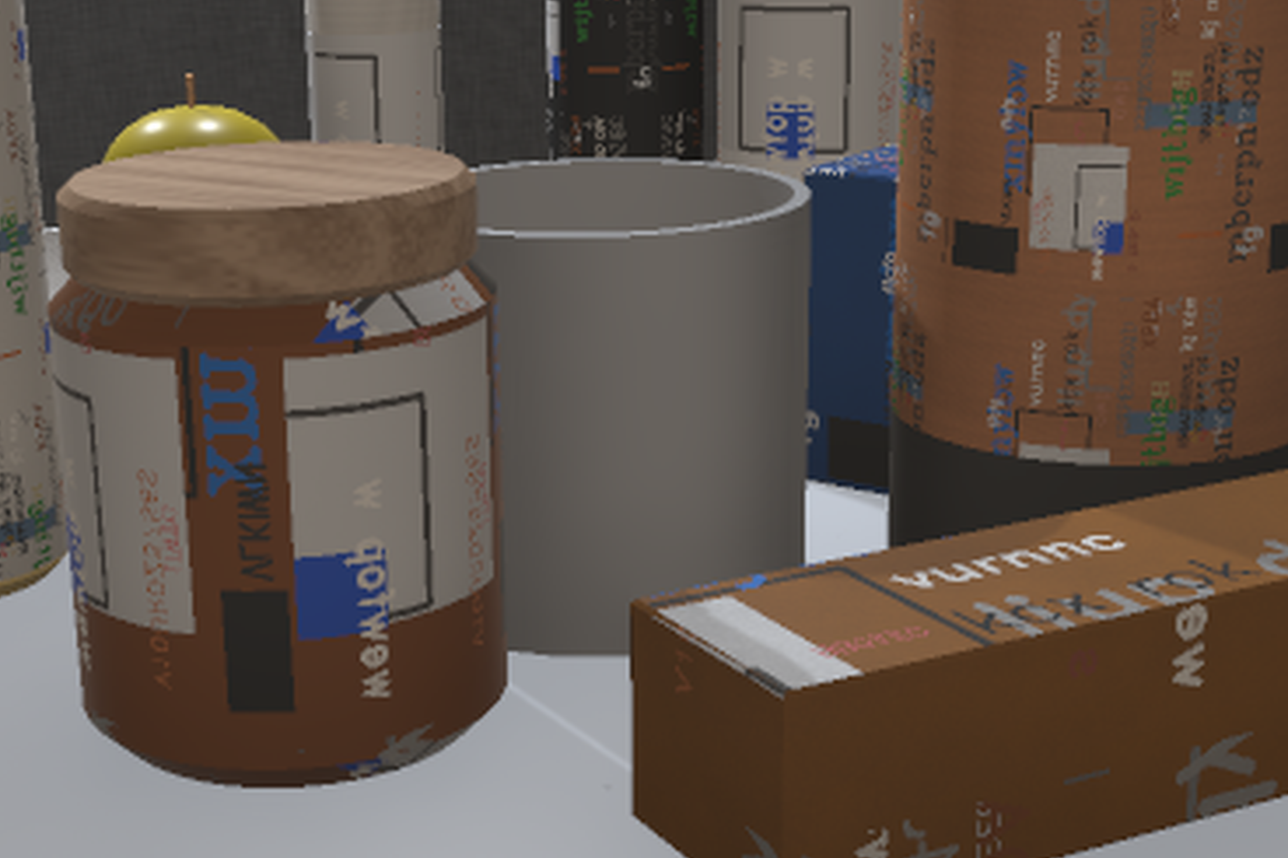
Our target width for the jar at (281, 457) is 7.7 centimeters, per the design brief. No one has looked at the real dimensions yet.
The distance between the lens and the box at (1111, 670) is 33 centimeters.
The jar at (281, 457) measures 7 centimeters across.
